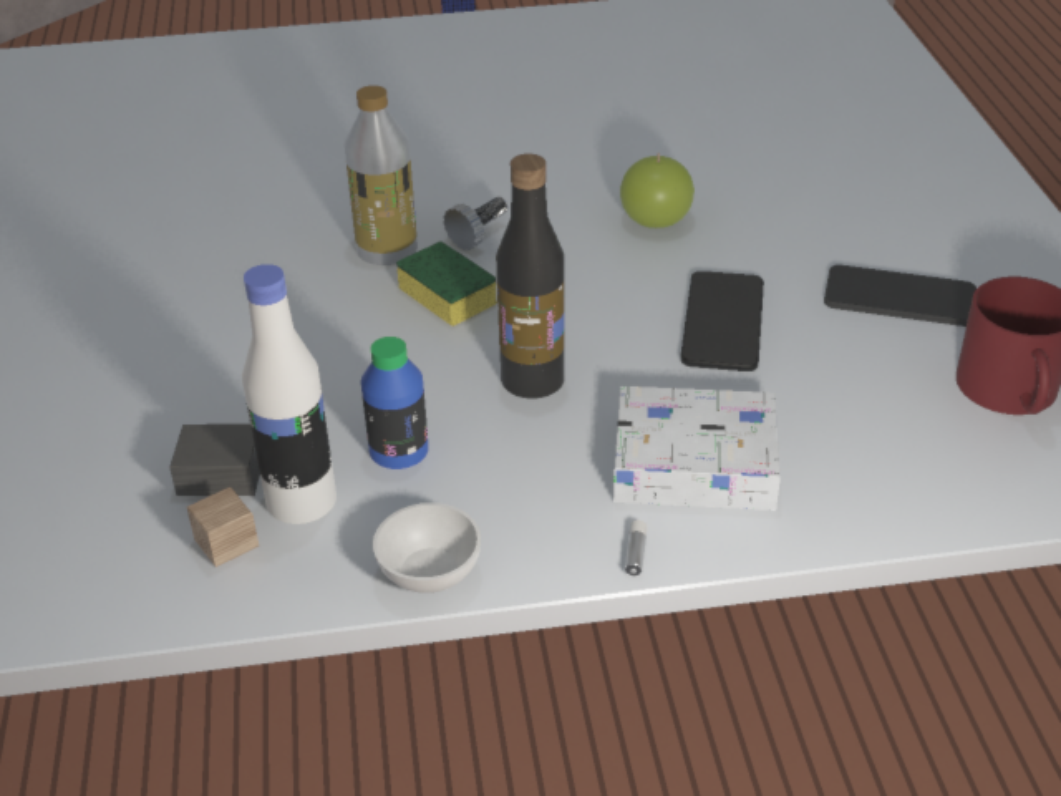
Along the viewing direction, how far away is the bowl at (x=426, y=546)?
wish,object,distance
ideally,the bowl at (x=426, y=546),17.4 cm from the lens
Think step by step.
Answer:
Real span ≈ 8.4 cm
Edge pixels: (373, 548), (479, 548)
Span in pixels = 479 − 373 = 106 px
Focal length ≈ 1410 px
Depth = focal length × real span / span in pixels = 1410 × 8.4 / 106 = 111.7 cm
